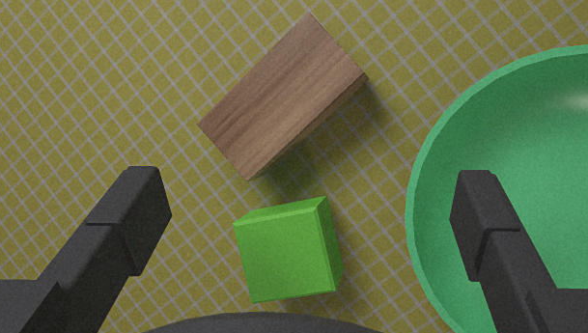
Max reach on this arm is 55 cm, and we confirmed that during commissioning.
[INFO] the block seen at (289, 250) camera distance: 17 cm.
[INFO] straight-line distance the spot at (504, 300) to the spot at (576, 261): 10.2 cm.
